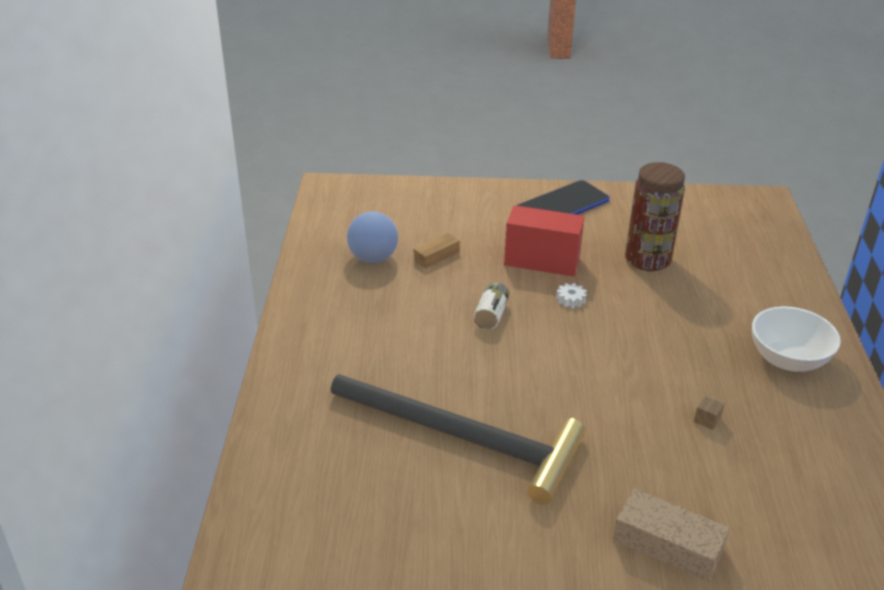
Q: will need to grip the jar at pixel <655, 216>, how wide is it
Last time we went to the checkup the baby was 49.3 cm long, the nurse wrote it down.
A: 6.5 cm
